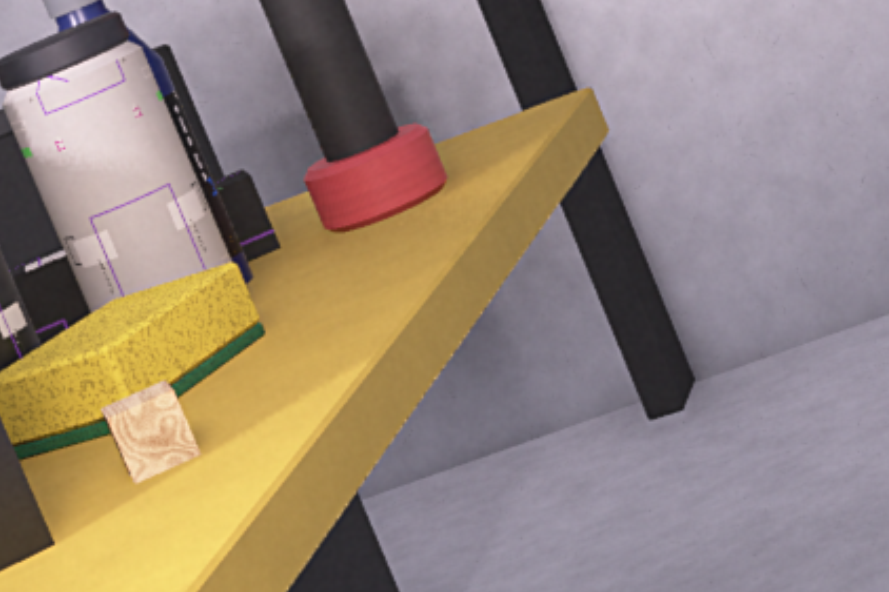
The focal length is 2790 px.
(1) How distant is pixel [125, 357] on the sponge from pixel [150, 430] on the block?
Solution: 4.5 in.
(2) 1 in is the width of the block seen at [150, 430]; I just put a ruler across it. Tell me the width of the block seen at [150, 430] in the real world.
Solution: 1 in.
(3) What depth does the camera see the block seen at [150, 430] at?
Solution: 39.1 in.
